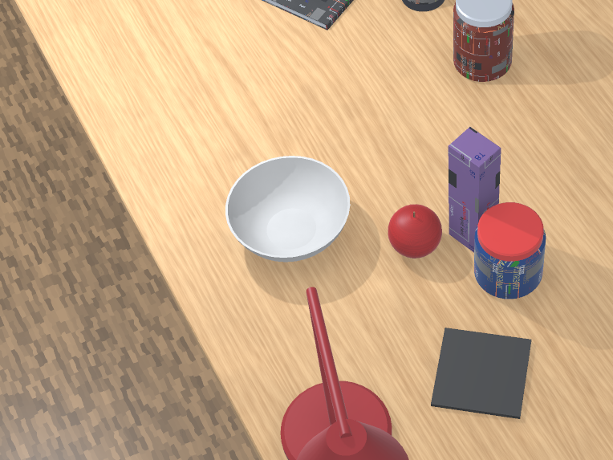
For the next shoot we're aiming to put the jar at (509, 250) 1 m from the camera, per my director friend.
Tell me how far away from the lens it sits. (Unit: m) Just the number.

1.72

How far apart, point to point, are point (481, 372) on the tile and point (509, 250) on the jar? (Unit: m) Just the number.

0.15

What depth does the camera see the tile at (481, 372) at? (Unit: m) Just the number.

1.74

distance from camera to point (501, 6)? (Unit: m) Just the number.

1.92

